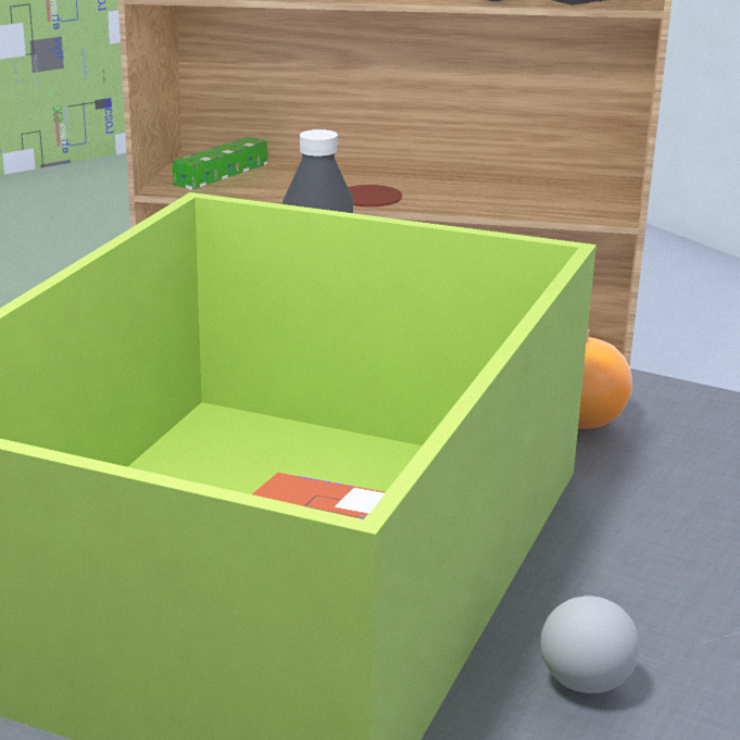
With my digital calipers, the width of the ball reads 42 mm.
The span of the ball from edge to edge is 42 mm.
